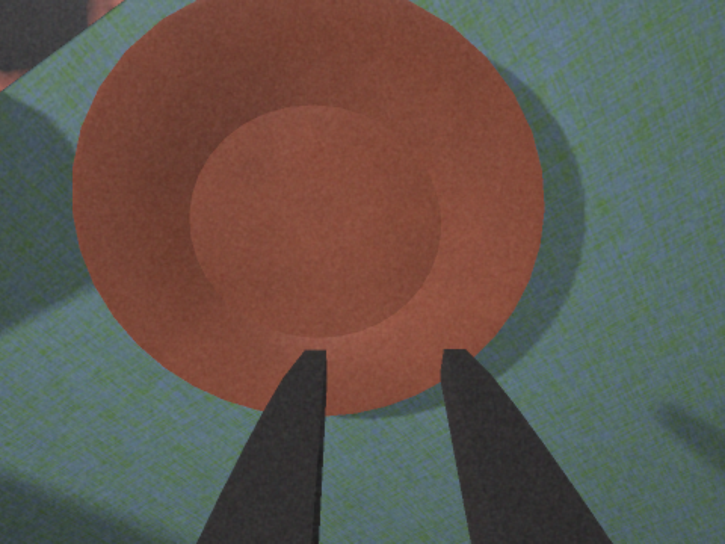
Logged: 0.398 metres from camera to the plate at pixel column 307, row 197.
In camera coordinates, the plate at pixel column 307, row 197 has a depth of 0.398 metres.
